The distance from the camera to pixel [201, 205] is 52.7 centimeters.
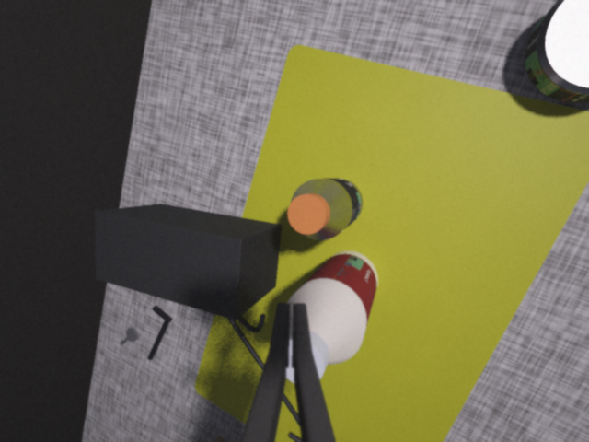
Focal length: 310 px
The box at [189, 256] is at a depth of 38.9 centimeters.
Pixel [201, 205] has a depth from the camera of 52.7 centimeters.
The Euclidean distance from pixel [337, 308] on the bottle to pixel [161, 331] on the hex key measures 43.5 centimeters.
